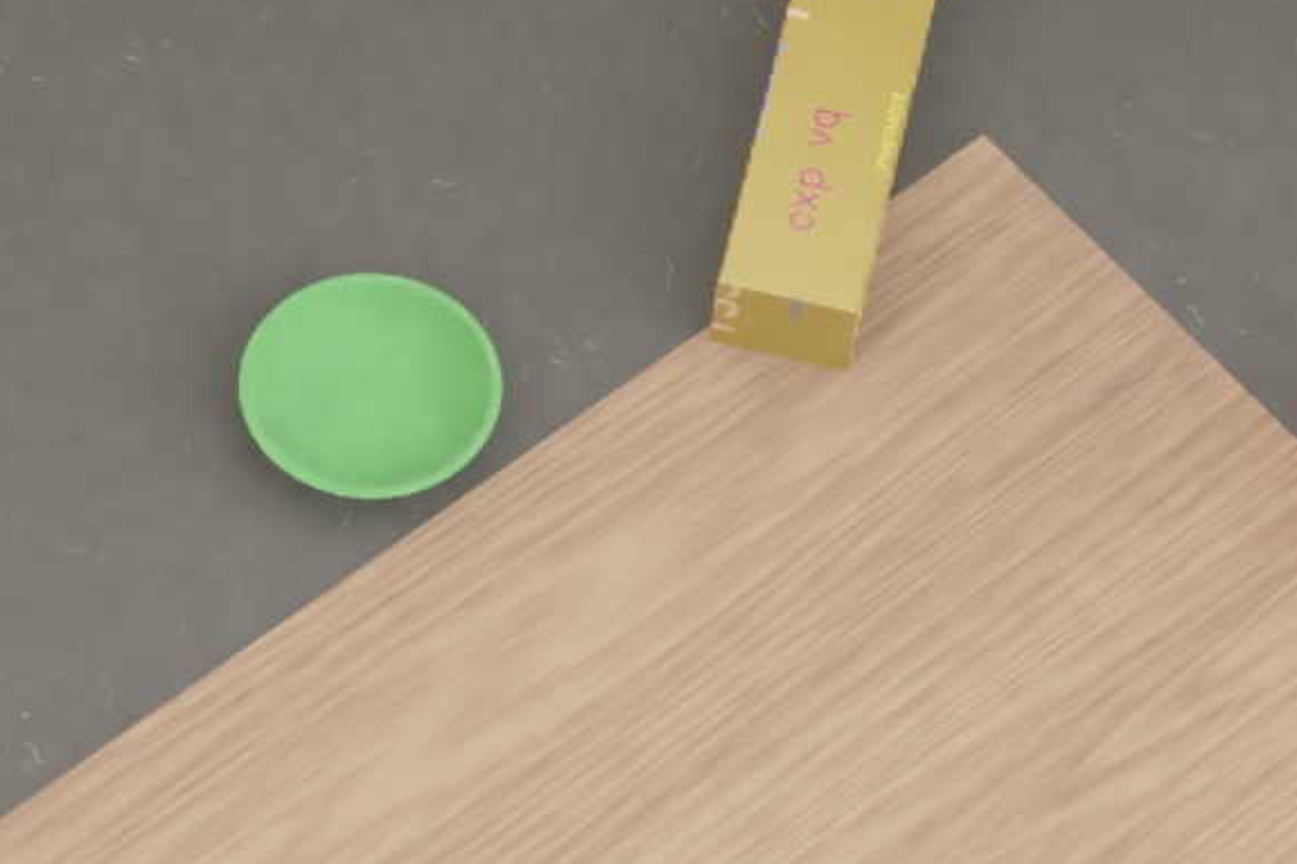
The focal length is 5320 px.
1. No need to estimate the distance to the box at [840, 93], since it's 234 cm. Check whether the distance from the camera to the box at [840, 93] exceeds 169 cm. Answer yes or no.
yes
